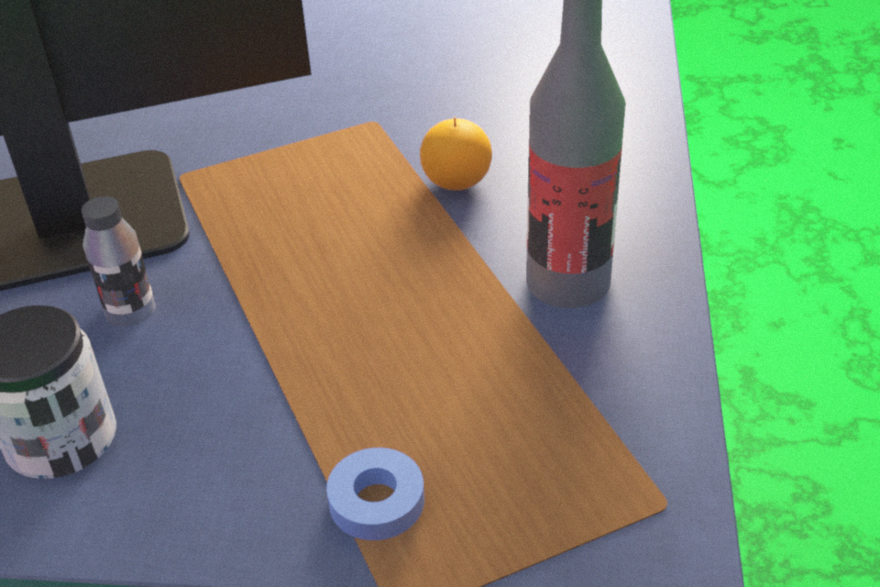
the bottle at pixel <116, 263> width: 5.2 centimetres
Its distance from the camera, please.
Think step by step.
Real size ≈ 5.2 cm (your figure)
Opposite edges: (89, 269), (140, 253)
Size in pixels = √((140 - 89)² + (269 - 253)²) = 53 px
Focal length ≈ 1140 px
Depth = focal length · real size / size in pixels = 1140 · 5.2 / 53 = 111.8 cm
